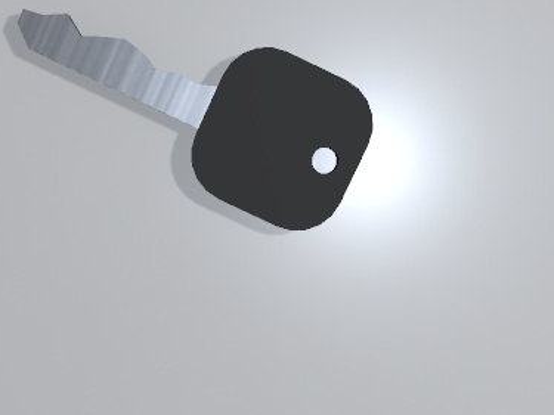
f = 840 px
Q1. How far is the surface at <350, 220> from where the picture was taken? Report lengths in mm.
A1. ~130 mm

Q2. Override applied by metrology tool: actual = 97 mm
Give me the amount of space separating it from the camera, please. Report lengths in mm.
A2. 97 mm

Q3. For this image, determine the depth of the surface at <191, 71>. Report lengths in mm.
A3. ~95 mm

